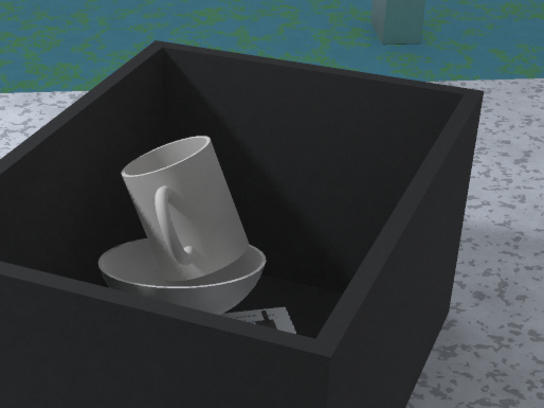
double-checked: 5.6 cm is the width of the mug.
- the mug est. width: 5.6 cm.
